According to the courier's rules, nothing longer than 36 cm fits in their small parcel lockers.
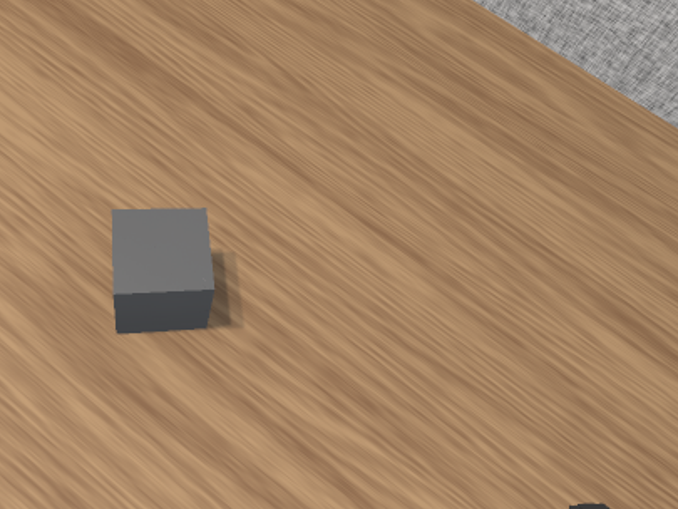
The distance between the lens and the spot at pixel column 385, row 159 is 28 cm.
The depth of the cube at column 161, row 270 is 20 cm.
